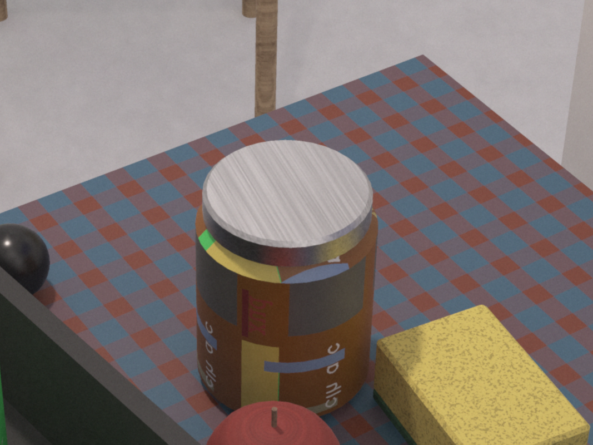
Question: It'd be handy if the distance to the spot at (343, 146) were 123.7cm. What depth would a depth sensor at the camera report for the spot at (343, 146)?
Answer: 107.6cm

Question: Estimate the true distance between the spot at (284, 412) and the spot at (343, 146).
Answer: 27.8cm

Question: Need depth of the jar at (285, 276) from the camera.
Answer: 84.3cm

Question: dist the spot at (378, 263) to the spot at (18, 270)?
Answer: 19cm

